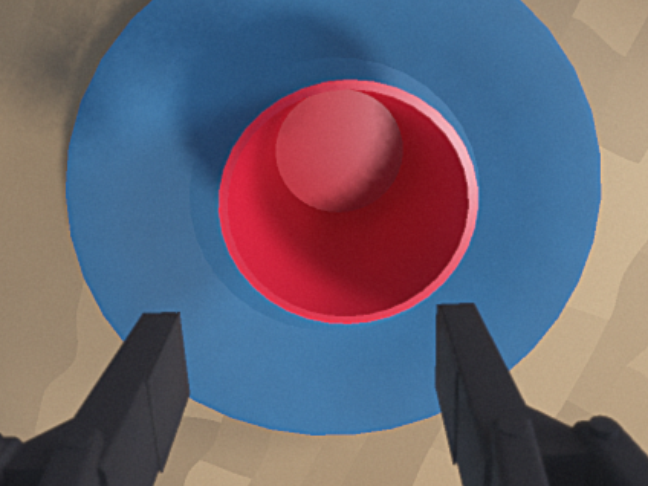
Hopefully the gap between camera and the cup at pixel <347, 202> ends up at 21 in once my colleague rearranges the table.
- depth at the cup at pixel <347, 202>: 12.4 in
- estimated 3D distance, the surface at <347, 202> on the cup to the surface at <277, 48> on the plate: 3 in
